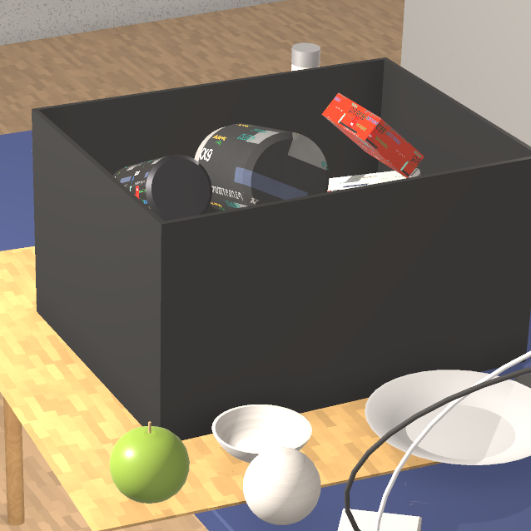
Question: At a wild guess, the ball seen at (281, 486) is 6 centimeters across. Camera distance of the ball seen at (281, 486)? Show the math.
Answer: Real span ≈ 6.5 cm
Opposite edges: (254, 513), (309, 458)
Span in pixels = √((309 − 254)² + (513 − 458)²) = 78 px
Focal length ≈ 2050 px
Distance from the camera = focal length × real span ÷ span in pixels = 2050 × 6.5 ÷ 78 = 170.8 cm
